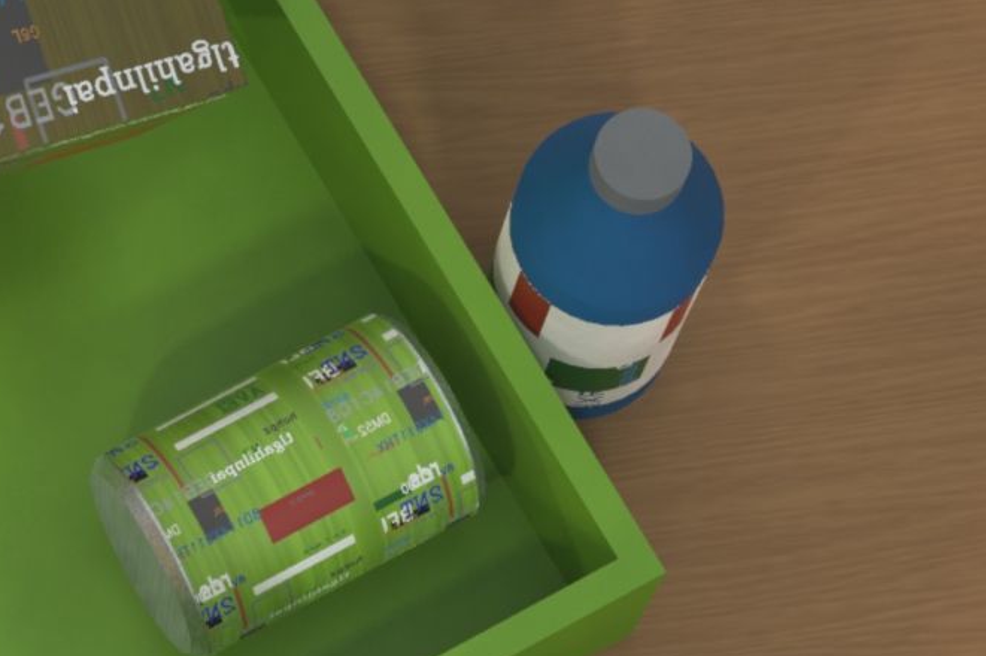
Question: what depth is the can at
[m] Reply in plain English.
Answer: Close to 1.53 m.

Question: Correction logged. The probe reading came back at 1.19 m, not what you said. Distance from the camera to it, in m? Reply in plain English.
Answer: The depth is 1.19 m.

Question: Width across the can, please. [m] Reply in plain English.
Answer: 0.06 m wide.

